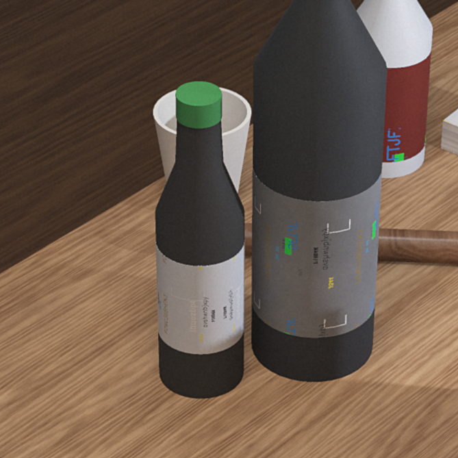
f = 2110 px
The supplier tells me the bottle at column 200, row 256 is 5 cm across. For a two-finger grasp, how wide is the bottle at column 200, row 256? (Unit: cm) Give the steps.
True size ~ 5.0 cm (from the question)
There's nothing to calculate: the width is 5.0 cm.
